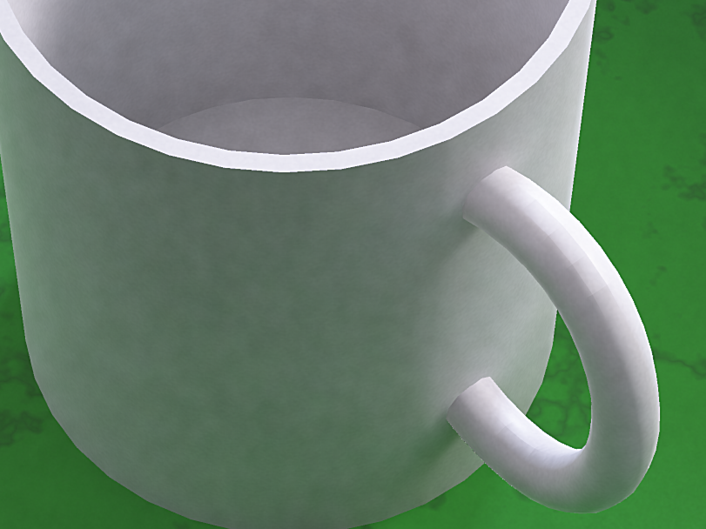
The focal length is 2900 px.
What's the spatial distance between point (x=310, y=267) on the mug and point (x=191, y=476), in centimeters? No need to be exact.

Around 6 cm

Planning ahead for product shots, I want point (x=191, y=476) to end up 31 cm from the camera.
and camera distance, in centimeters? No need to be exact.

Around 47 cm

